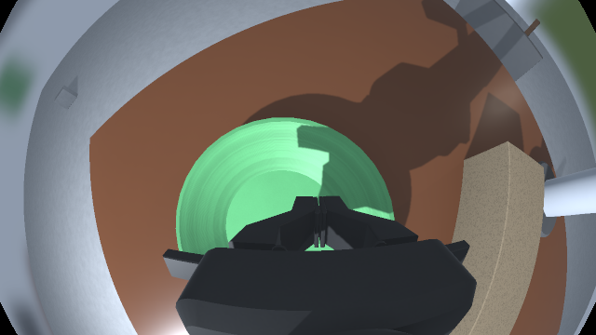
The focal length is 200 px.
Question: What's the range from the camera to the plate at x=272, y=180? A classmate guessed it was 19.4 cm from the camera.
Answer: 14.1 cm

